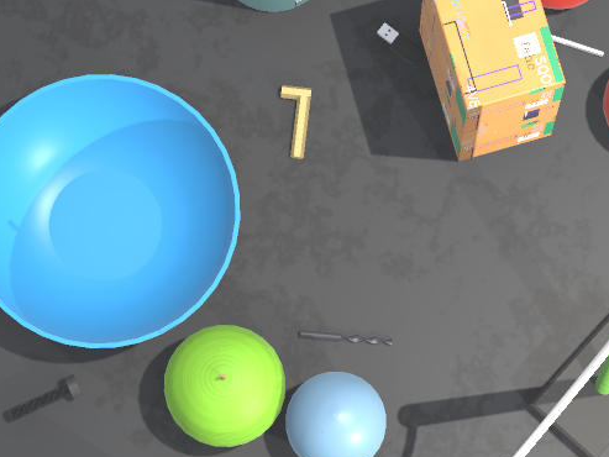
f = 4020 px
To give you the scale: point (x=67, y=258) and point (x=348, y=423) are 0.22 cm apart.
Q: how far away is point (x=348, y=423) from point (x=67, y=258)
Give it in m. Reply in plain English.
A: It looks closer to 0.22 meters, so I'd double-check that 0.22 cm.
